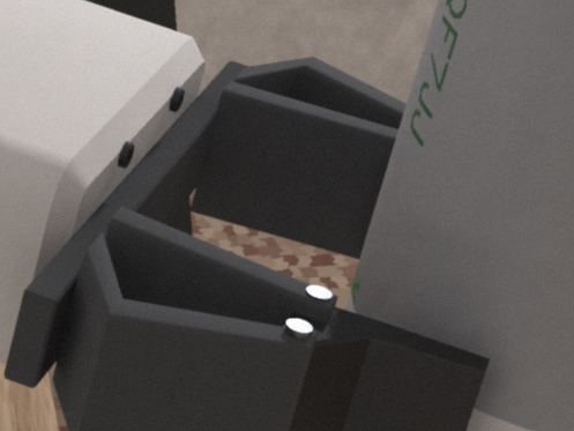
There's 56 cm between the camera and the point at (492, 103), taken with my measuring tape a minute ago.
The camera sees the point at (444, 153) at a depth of 57.4 cm.
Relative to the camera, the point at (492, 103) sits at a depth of 56 cm.
